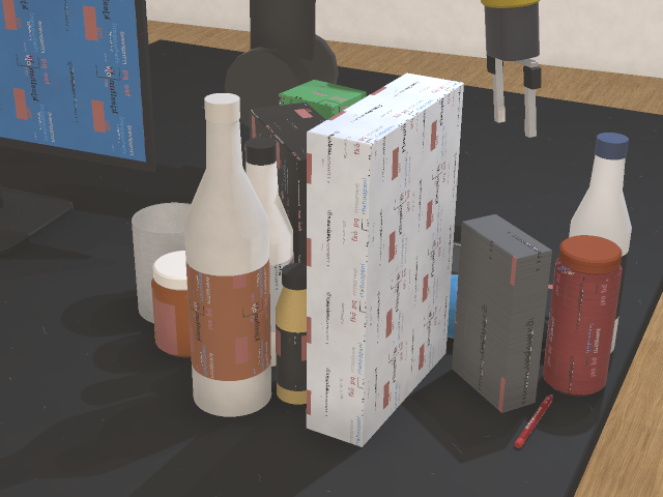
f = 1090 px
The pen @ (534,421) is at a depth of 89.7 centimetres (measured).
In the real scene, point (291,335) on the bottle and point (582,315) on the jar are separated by 24.1 centimetres, point to point.
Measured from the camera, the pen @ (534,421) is 89.7 centimetres away.
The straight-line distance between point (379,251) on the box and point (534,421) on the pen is 20.9 centimetres.
